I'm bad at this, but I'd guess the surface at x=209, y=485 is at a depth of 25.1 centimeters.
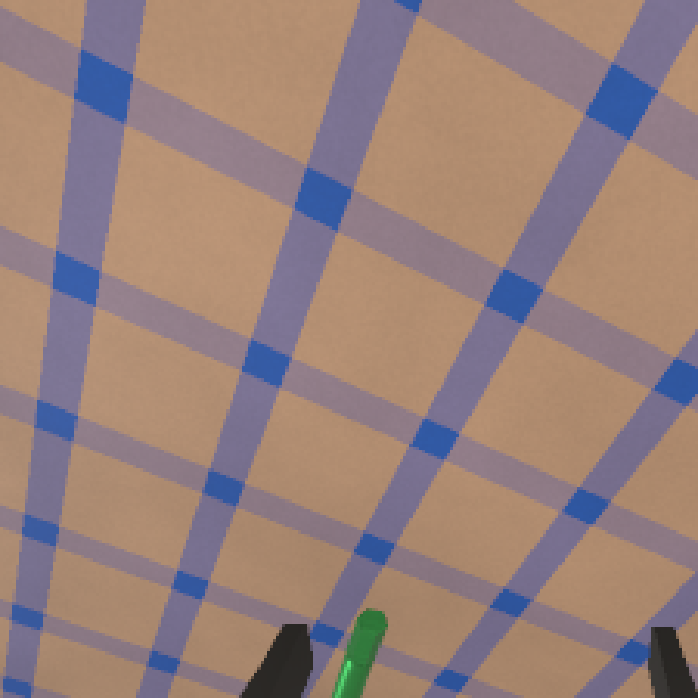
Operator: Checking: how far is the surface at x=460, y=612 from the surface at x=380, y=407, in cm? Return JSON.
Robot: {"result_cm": 5}
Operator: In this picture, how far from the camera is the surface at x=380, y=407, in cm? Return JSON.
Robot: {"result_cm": 11}
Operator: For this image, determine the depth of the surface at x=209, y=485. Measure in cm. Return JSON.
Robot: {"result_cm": 12.8}
